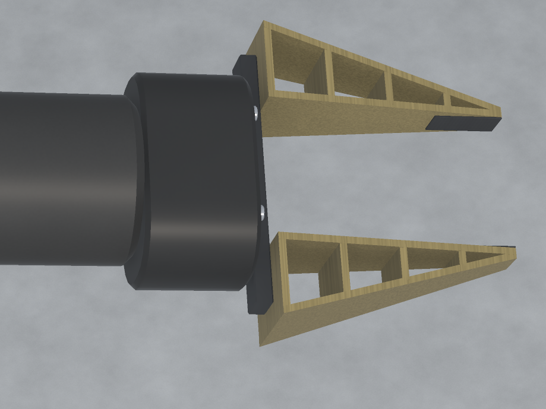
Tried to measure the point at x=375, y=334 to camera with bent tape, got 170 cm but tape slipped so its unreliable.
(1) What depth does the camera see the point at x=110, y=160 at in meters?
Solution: 0.739m
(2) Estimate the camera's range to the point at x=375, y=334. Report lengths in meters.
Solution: 2.168m
